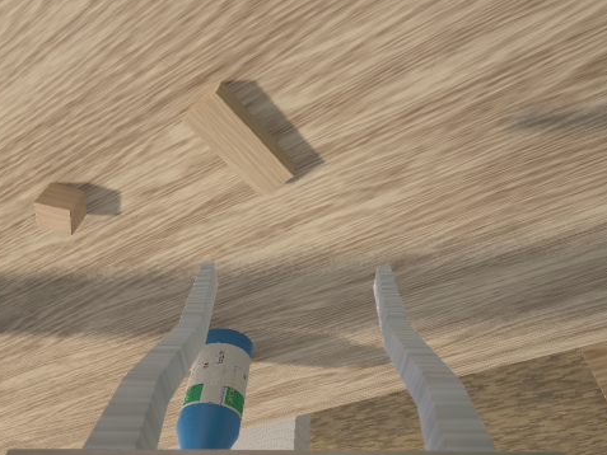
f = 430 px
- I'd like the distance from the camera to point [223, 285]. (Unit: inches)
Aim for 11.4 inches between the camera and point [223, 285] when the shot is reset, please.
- The camera depth at point [223, 285] is 13.5 inches.
